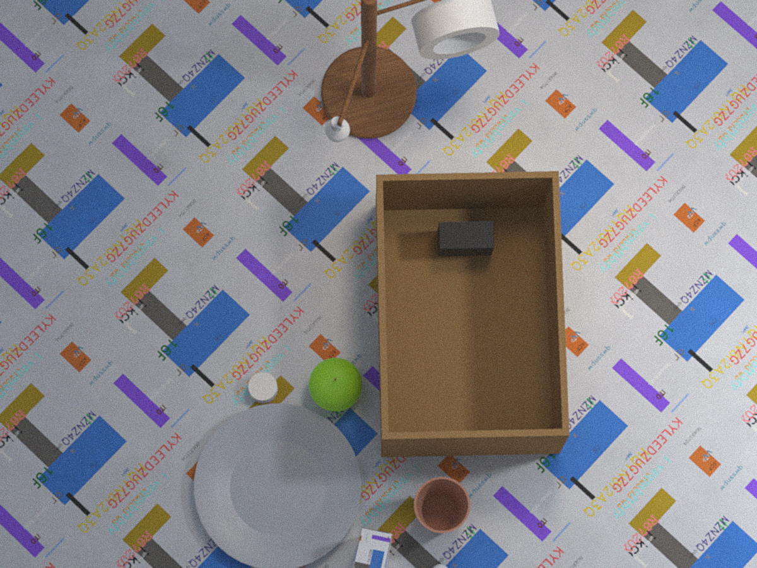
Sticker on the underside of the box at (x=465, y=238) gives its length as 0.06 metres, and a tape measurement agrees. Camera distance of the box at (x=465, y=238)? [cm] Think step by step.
Physical span ≈ 6.0 cm, as given
Edge pixels: (437, 239), (493, 238)
Span in the image = √((493 - 437)² + (239 - 238)²) = 56 px
Focal length ≈ 2280 px
Depth = focal length × physical span / span in the image = 2280 × 6.0 / 56 = 244.3 cm
